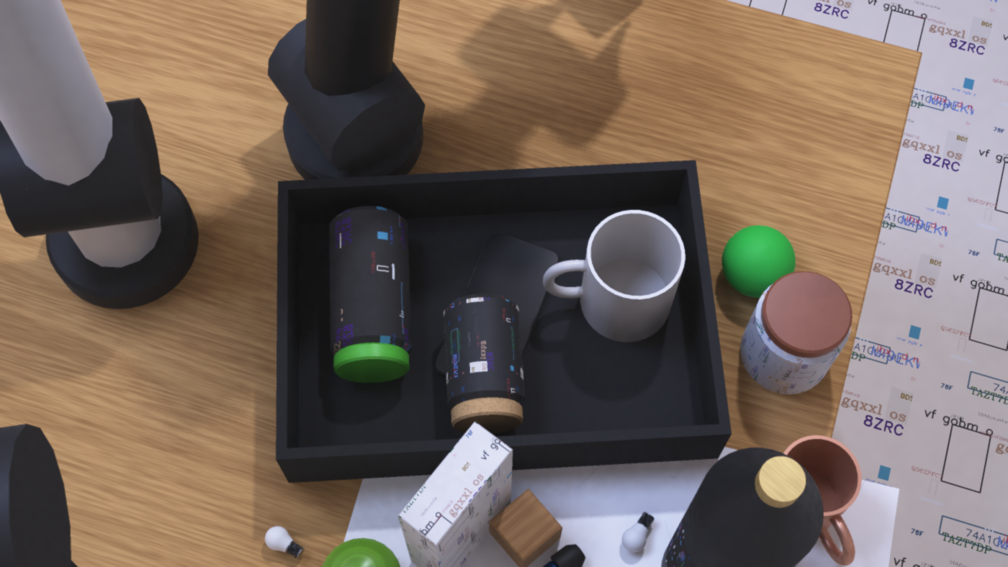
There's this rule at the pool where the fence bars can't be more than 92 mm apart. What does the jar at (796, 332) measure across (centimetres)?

8 cm.

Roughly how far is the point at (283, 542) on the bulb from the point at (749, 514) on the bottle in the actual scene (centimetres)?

43.8 cm.

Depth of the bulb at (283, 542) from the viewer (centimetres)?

115.1 cm.

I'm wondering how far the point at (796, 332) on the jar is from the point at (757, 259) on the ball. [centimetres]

9.8 cm.

